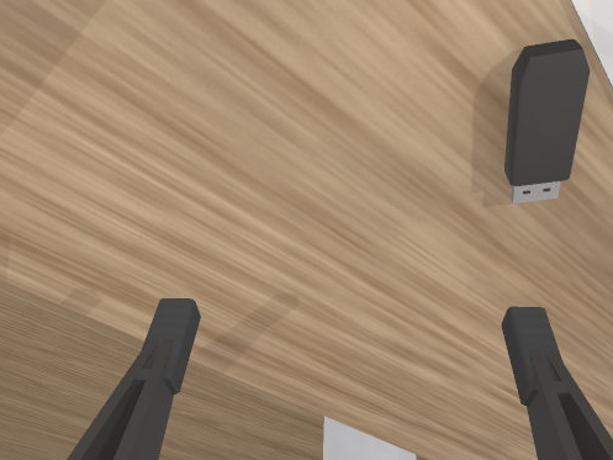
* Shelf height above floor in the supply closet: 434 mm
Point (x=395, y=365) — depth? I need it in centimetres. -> It's roughly 23.3 centimeters from the lens.
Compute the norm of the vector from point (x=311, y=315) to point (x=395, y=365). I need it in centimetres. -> Close to 5.6 centimeters.
